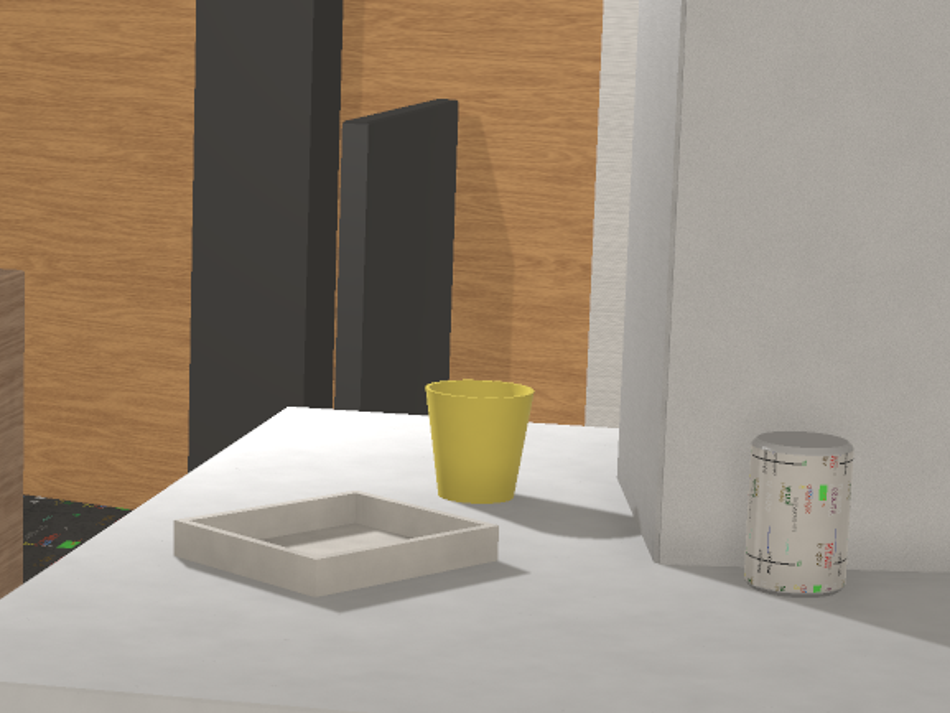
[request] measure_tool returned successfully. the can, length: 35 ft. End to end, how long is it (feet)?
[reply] I think there's been a mix-up: it looks like 0.4 ft, not 35 ft.
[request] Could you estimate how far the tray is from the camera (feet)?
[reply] 6.4 ft
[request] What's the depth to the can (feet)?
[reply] 5.9 ft
